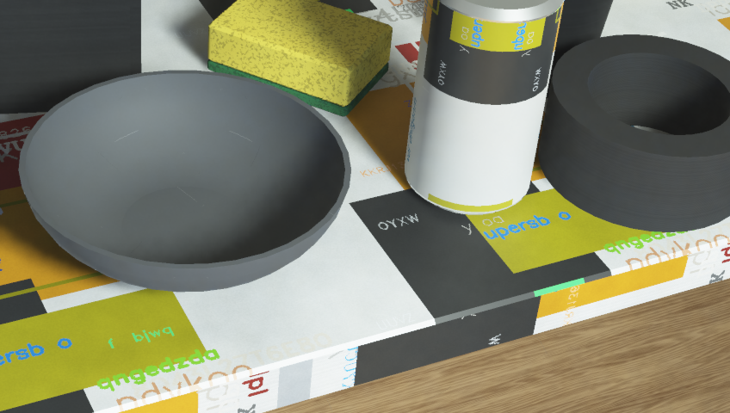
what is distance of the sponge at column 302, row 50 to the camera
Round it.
Around 85 cm.
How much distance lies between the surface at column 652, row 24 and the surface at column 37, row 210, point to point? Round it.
Around 43 cm.
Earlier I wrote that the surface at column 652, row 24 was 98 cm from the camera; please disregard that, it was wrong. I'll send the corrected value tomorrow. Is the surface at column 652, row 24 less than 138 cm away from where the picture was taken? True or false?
True.
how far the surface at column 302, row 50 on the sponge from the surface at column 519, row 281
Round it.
Around 19 cm.
